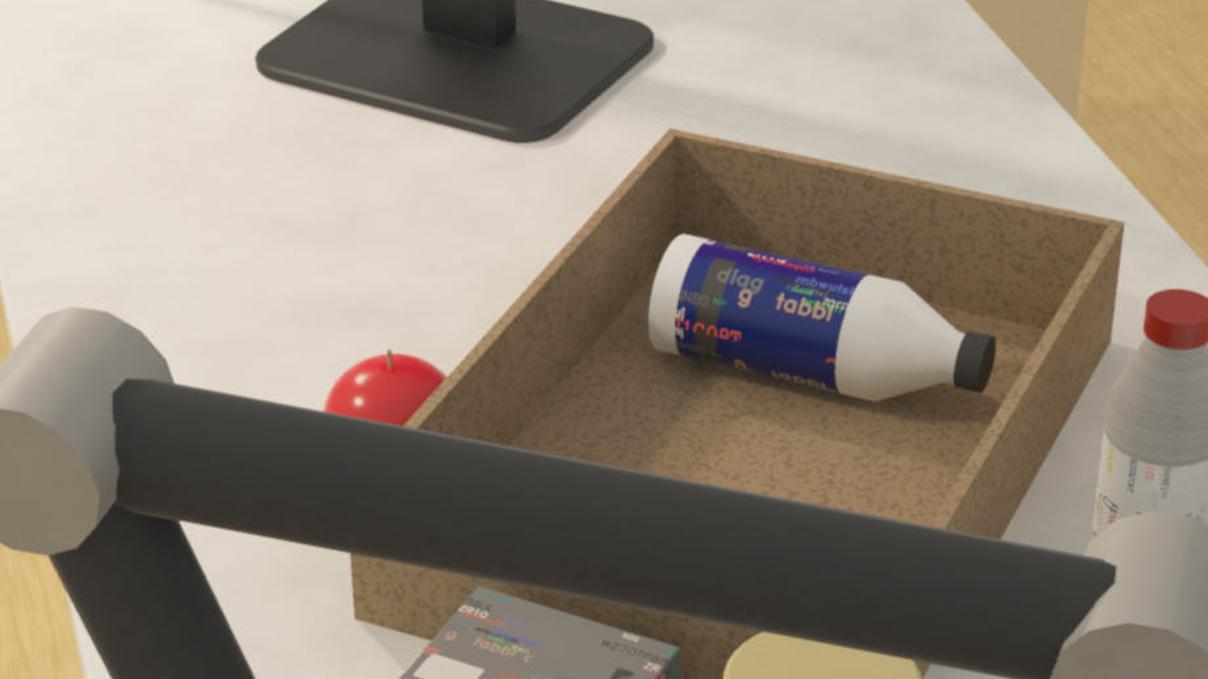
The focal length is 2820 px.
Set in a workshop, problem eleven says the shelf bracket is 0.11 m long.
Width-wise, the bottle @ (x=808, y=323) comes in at 0.06 m.
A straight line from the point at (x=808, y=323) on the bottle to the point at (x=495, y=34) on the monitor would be 0.44 m long.
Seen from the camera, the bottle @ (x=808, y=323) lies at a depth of 1.45 m.
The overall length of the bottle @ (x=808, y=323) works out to 0.18 m.
